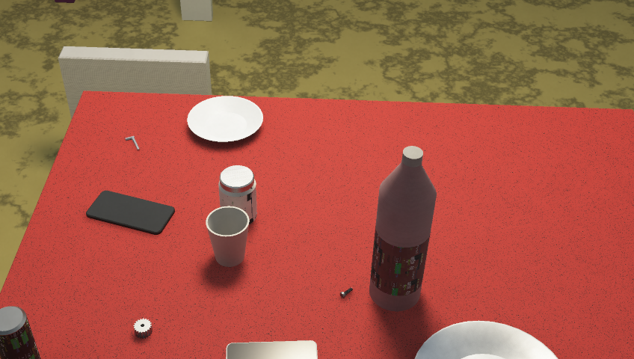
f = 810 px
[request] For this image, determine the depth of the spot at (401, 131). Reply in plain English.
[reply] The depth is 5.7 feet.
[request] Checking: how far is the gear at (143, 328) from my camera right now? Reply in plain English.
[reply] The gear at (143, 328) sits about 4.3 feet away.
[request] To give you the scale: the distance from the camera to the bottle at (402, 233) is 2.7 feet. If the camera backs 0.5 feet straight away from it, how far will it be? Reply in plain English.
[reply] It works out to 3.2 feet.
